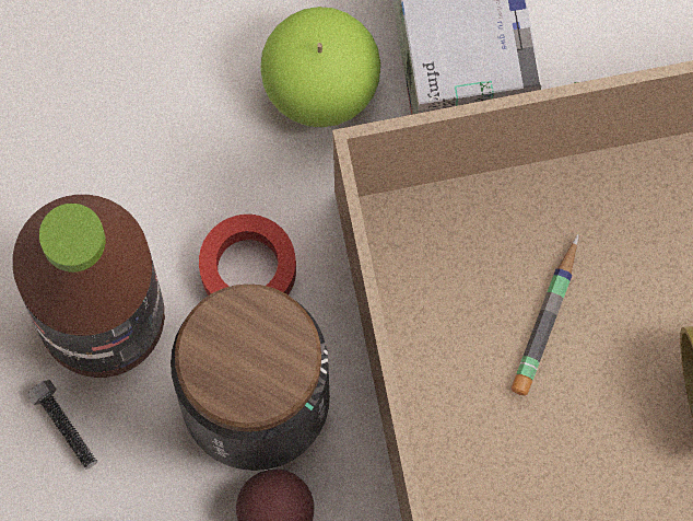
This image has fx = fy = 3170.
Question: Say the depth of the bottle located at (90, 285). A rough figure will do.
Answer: 1.5 meters

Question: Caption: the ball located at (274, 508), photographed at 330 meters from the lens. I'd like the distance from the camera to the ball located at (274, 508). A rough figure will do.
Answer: It looks closer to 1.6 meters, so I'd double-check that 330 meters.

